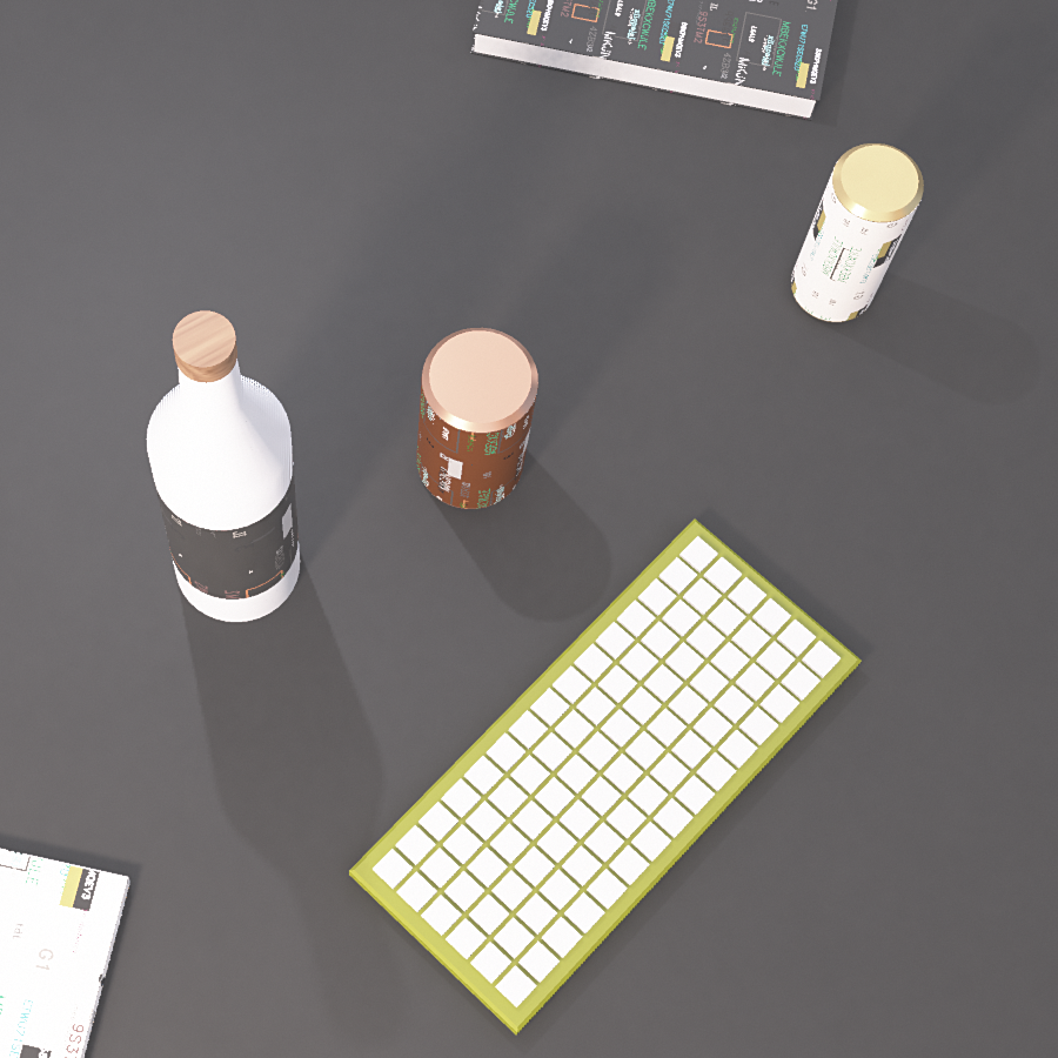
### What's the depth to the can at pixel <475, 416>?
117.9 cm.

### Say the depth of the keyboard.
121.3 cm.

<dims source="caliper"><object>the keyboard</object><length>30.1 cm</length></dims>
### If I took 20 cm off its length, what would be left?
10.1 cm.

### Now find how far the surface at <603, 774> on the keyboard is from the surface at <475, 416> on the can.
22.1 cm.

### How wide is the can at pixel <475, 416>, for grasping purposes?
6.4 cm.

